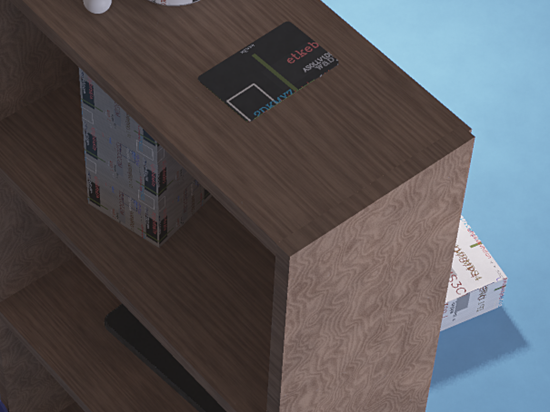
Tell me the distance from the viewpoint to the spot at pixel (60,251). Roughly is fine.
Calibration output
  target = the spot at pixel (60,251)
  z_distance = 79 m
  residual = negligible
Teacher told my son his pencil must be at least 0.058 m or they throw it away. Roughly 1.8 m. The 79 m figure must have the wrong number or unit.
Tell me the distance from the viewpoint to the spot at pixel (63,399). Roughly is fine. about 2 m
